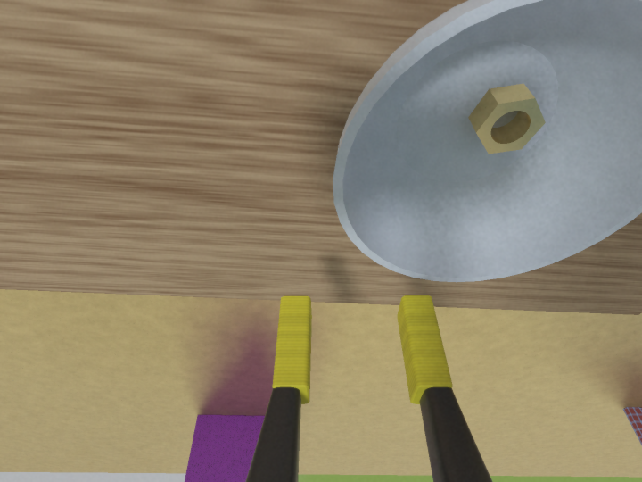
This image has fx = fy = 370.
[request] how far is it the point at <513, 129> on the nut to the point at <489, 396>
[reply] About 2348 mm
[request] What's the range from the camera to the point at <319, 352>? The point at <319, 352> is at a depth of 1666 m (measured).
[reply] It looks closer to 1666 mm, so I'd double-check that 1666 m.
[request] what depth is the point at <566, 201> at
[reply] About 141 mm
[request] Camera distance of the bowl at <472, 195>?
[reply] About 156 mm
